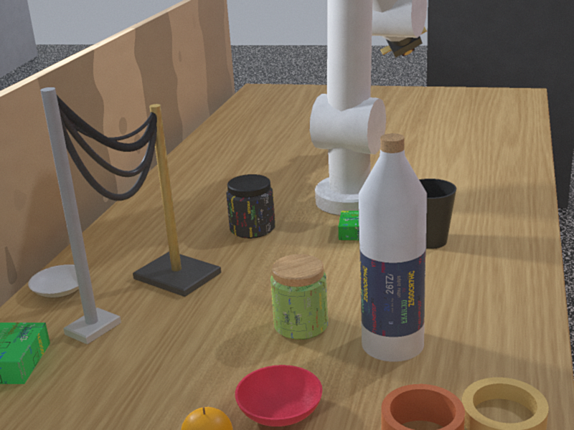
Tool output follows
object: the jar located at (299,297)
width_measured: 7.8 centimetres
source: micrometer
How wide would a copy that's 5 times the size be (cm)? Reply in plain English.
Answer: That would be 39 centimetres.
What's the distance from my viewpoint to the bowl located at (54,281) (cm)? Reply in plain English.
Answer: The camera depth at the bowl located at (54,281) is 134.6 centimetres.
